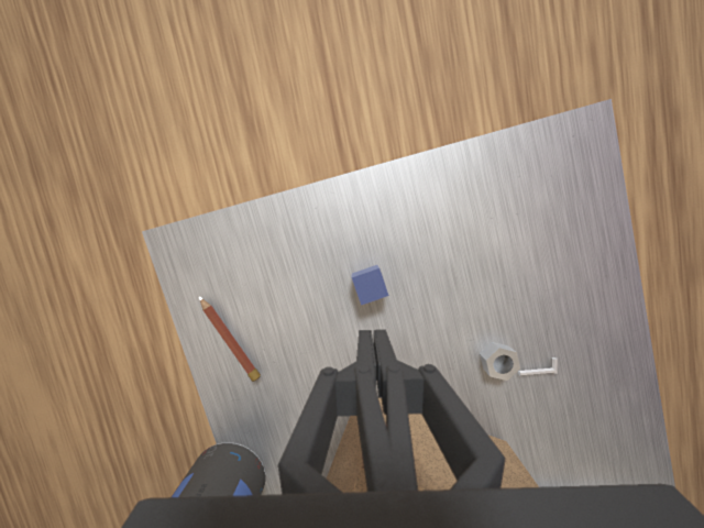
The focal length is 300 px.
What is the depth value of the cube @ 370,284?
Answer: ~9 inches
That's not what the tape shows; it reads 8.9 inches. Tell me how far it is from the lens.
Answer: 8.9 inches
